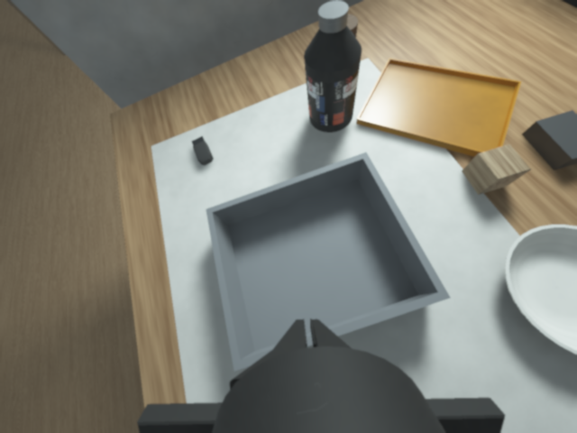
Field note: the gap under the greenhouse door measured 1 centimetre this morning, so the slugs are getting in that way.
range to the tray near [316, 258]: 27 centimetres
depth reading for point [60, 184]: 137 centimetres
